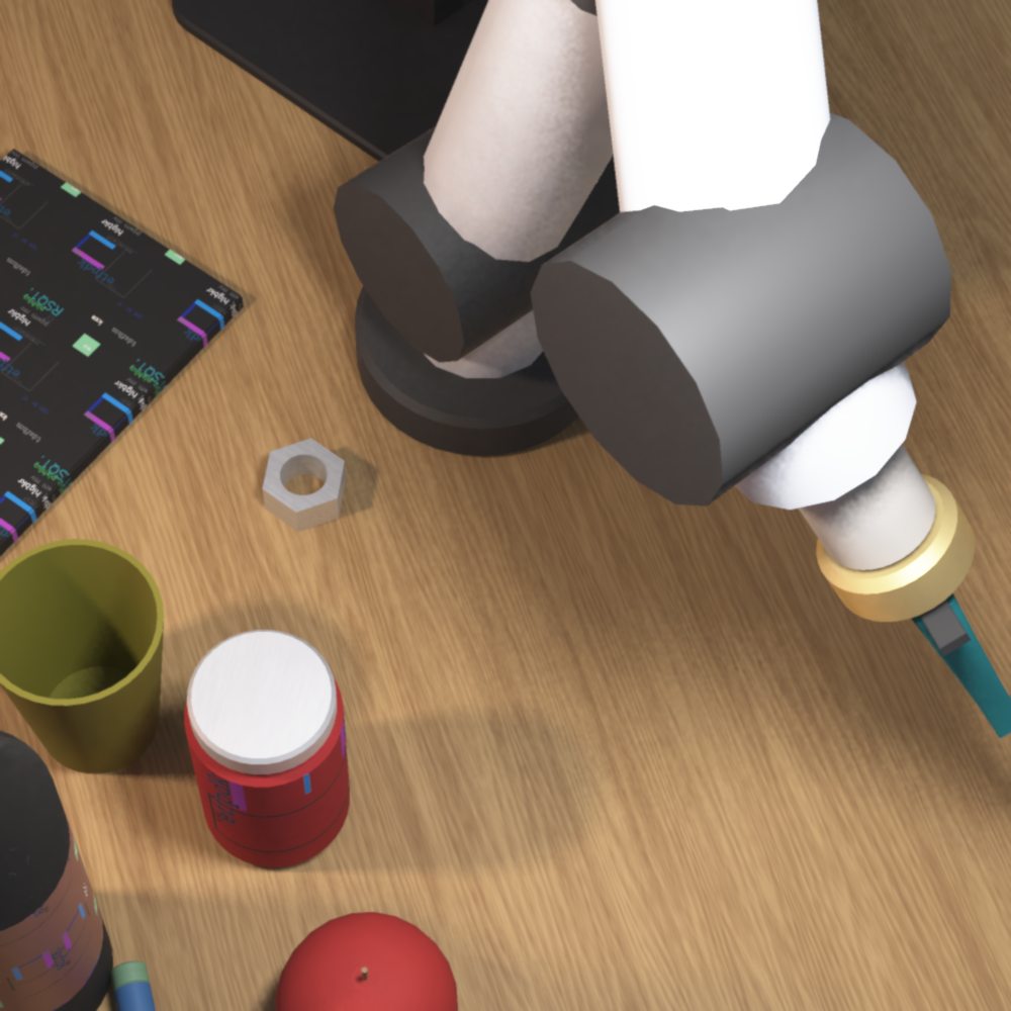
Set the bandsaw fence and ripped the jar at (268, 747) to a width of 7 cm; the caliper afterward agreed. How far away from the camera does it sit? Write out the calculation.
Real span ≈ 7.0 cm, as given
Edges: (193, 761), (345, 735)
Span in pixels = √((345 − 193)² + (761 − 735)²) = 154 px
Focal length ≈ 2330 px
Depth = focal length × real span ÷ span in pixels = 2330 × 7.0 ÷ 154 = 105.9 cm
